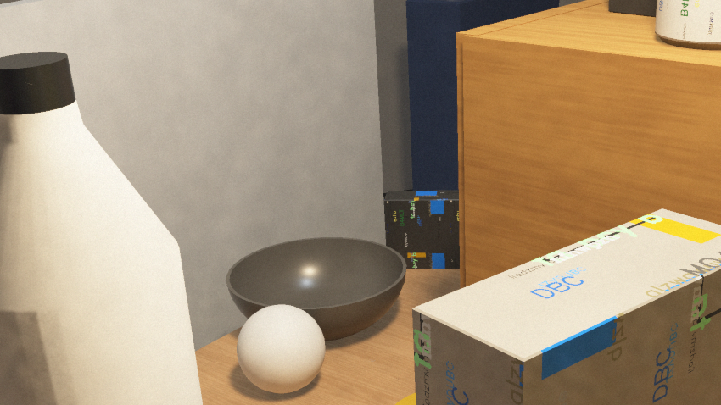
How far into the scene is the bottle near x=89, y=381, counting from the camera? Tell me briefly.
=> Maybe 36.4 centimetres.
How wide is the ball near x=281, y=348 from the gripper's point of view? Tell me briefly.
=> About 6.5 centimetres across.
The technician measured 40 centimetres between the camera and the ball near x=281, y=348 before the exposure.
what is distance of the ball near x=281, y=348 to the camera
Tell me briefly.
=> No need to estimate: it's 40 centimetres.
